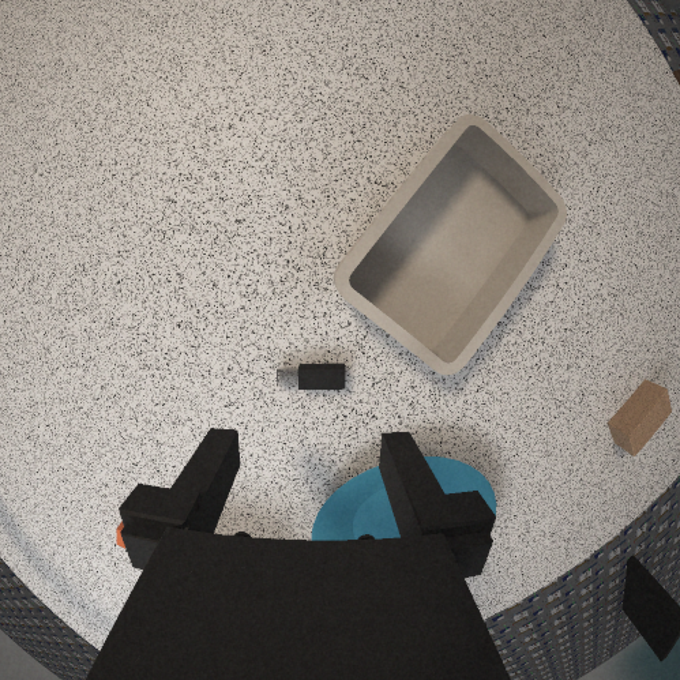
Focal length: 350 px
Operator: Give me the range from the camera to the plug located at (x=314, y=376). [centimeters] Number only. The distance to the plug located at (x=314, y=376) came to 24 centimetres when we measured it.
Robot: 24
